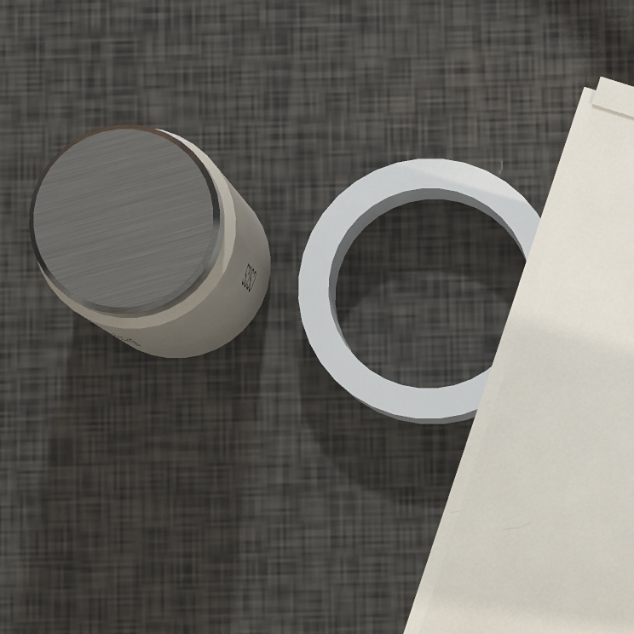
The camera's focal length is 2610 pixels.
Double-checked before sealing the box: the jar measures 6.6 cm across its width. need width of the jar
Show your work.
True span ≈ 6.6 cm (your figure)
No estimate is needed, so the answer is 6.6 cm.
